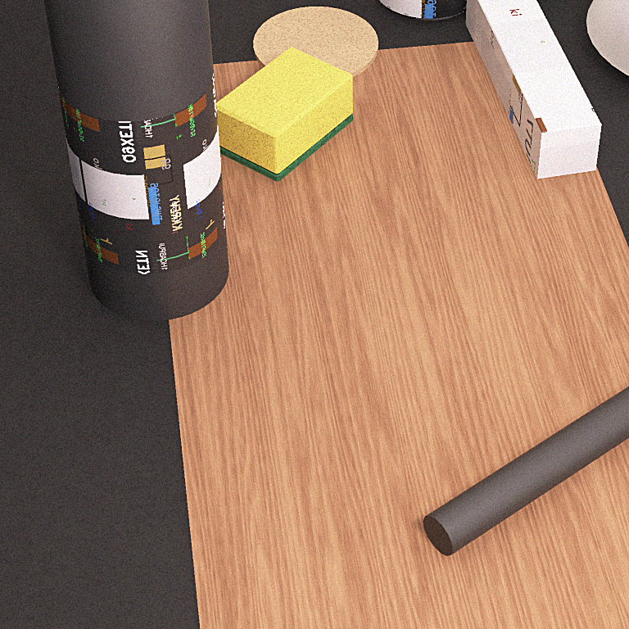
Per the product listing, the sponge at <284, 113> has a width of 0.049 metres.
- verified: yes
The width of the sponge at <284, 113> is 0.049 metres.
